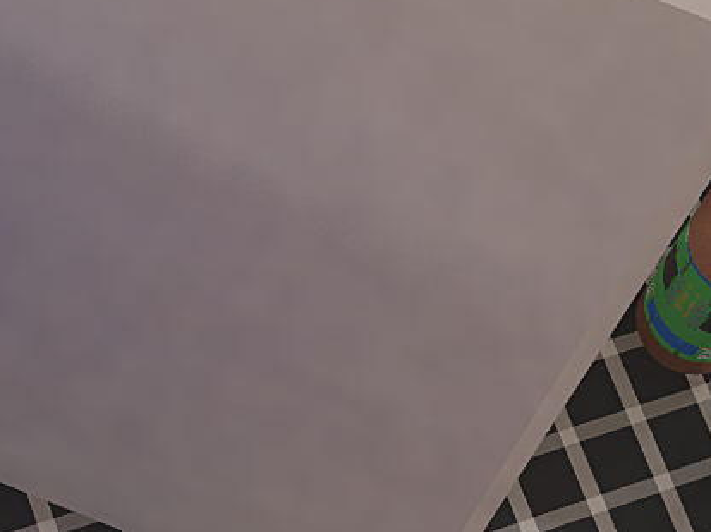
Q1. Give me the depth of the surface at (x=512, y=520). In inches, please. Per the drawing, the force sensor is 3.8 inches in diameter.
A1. Around 45.5 inches.

